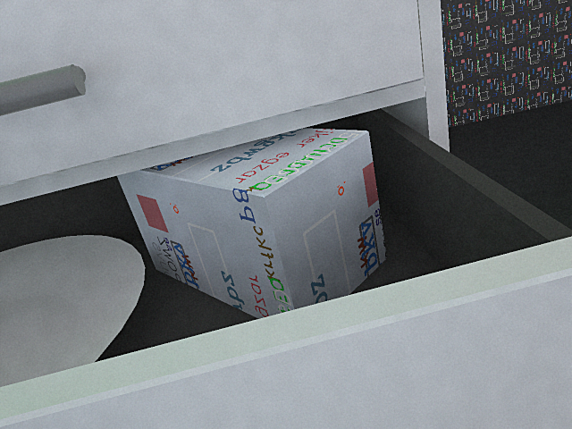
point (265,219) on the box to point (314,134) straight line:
6.6 centimeters.
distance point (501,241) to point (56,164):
18.6 centimeters.
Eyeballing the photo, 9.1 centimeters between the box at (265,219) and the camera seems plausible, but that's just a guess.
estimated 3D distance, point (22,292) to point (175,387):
24 centimeters.
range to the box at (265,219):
17.1 centimeters.
